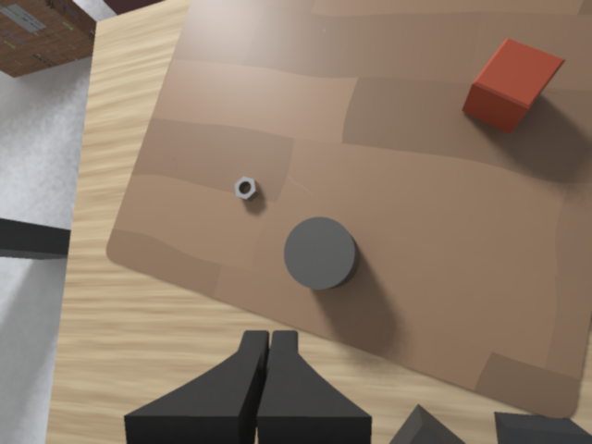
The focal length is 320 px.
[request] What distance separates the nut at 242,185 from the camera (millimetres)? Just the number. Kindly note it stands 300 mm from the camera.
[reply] 300
